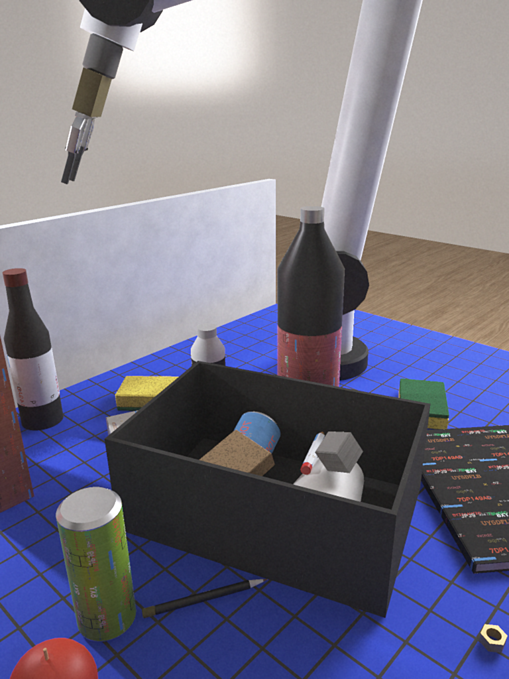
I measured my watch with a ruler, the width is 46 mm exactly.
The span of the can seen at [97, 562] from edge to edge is 51 mm.
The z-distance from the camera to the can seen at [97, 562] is 468 mm.
